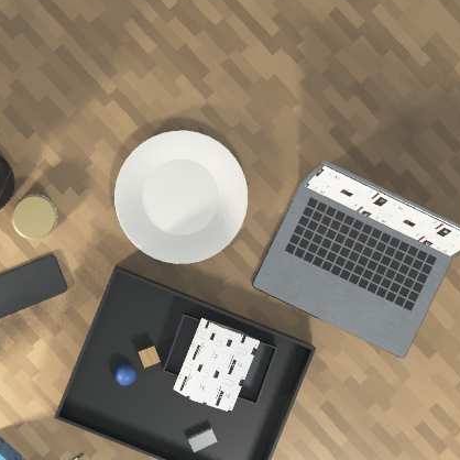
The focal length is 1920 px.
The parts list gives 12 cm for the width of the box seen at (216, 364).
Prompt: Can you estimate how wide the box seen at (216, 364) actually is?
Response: 12 cm.

